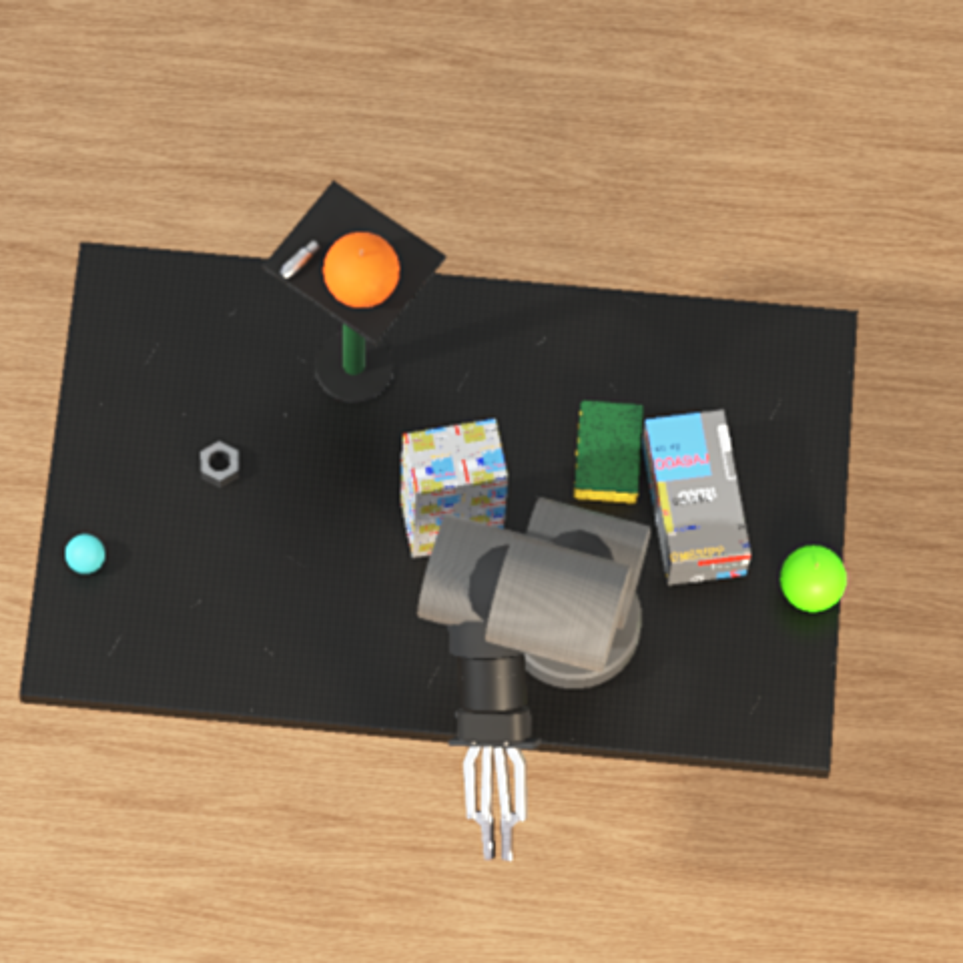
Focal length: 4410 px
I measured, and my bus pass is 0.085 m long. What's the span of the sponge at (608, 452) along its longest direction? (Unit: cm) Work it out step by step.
Depth ≈ 461.4 cm
Opposite edges: (605, 498), (612, 404)
Size in pixels = sqrt((612 - 605)^2 + (498 - 404)^2) = 94 px
Actual size = depth * size in pixels / focal length = 461.4 * 94 / 4410 = 9.8 cm
